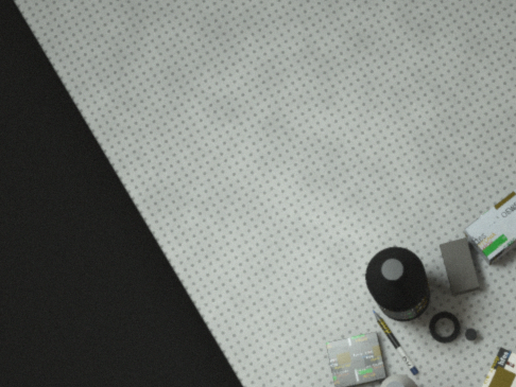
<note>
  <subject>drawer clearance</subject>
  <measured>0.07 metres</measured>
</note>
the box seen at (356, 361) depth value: 2.2 metres.
